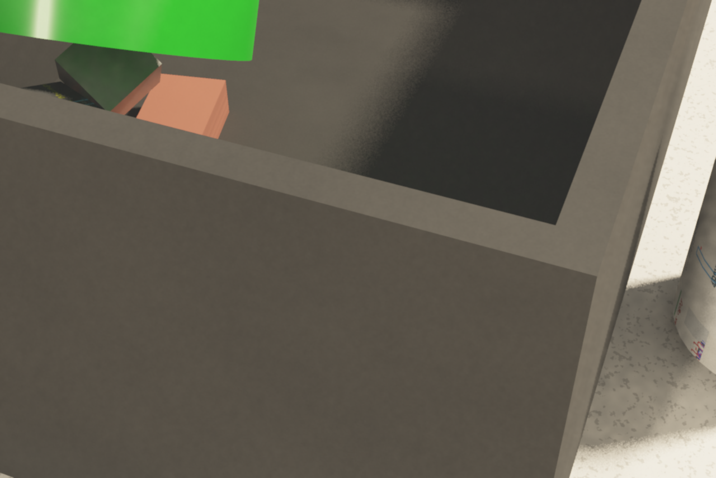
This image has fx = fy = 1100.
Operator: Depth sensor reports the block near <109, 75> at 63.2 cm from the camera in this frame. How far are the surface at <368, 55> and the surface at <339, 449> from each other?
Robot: About 42.1 cm.
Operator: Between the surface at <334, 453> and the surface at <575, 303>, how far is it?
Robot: About 13.7 cm.
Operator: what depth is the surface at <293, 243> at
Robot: About 33.6 cm.
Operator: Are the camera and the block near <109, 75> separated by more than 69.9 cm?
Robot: No.
